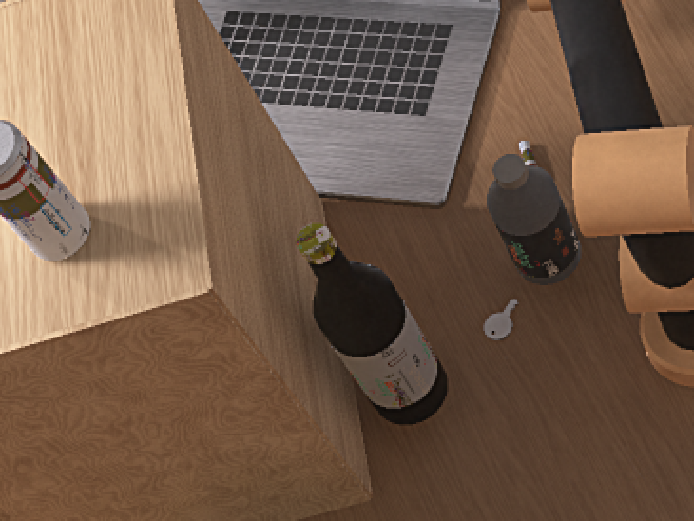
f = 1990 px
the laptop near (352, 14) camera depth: 7 feet
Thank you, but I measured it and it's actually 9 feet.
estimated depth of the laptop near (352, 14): 9 feet
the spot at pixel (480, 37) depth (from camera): 8.7 feet
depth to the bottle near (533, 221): 7.7 feet
